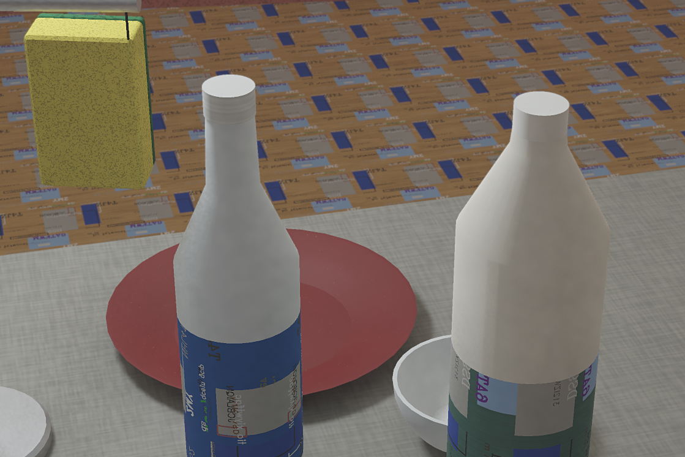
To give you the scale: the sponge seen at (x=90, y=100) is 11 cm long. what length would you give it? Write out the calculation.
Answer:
Physical size = 11.0 cm, as given
There's nothing to calculate: the length is 11.0 cm.
